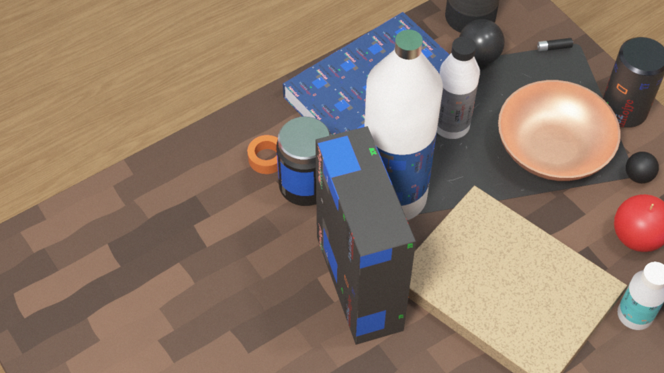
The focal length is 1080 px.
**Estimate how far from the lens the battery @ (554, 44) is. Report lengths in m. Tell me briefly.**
1.57m from the camera.

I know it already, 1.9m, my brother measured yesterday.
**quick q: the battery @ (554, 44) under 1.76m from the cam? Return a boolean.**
False

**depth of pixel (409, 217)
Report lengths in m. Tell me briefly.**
Depth: 1.71m.

